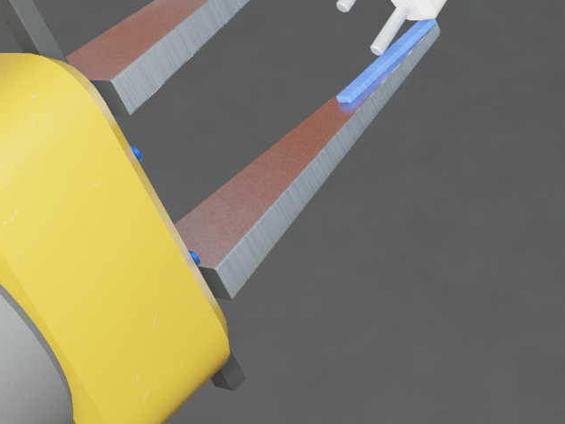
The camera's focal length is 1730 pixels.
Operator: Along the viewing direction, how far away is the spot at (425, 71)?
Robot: approximately 192.9 cm
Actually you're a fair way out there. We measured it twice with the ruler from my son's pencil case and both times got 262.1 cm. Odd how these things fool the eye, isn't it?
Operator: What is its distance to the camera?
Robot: 262.1 cm
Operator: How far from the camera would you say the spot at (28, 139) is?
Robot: approximately 56.3 cm
